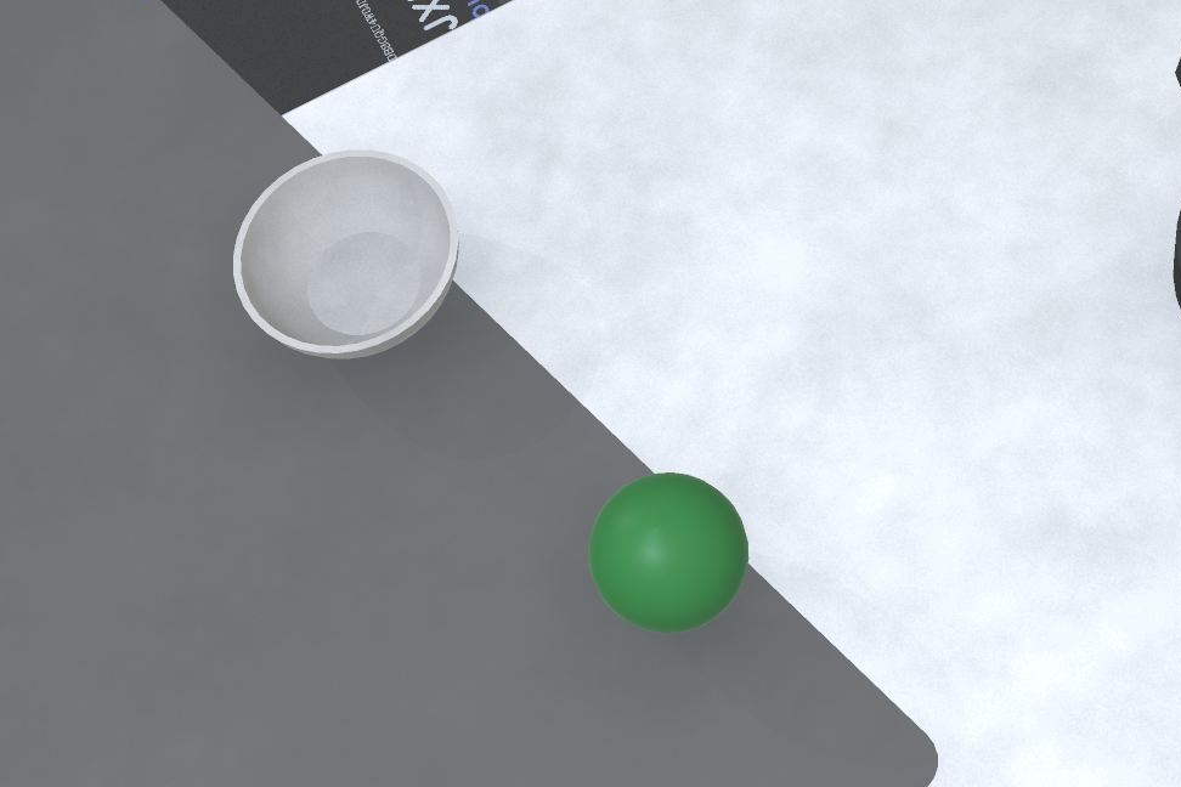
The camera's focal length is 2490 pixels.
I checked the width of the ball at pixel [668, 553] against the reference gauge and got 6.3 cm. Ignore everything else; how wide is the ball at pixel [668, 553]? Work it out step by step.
Actual span ~ 6.3 cm, as given
So the width is 6.3 cm.
